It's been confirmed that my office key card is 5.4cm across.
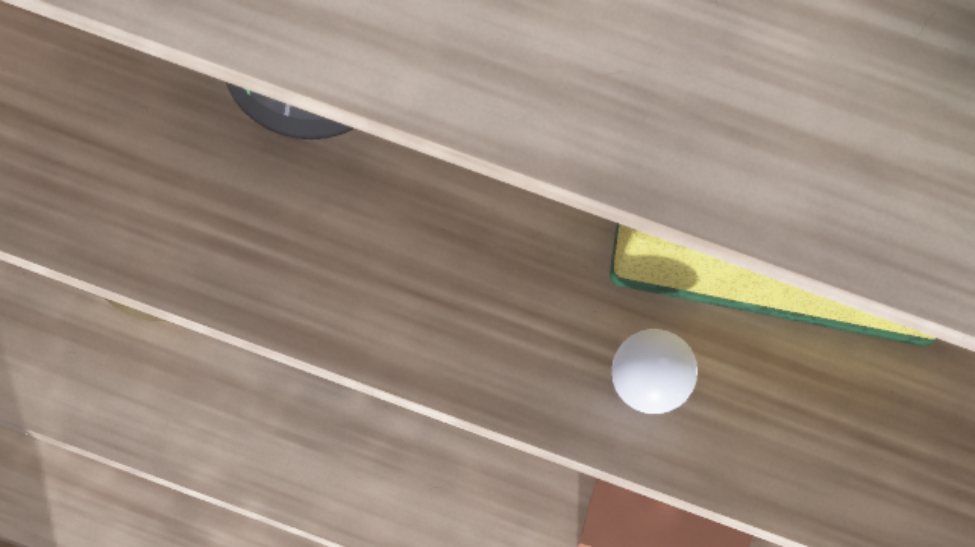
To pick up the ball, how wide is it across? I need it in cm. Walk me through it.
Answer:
Distance from the camera: about 71.1 cm
Edge pixels: (611, 371), (696, 371)
Span in the image = 696 - 611 = 85 px
Focal length: about 2180 px
Actual span = distance from the camera * span in the image / focal length = 71.1 * 85 / 2180 = 2.8 cm
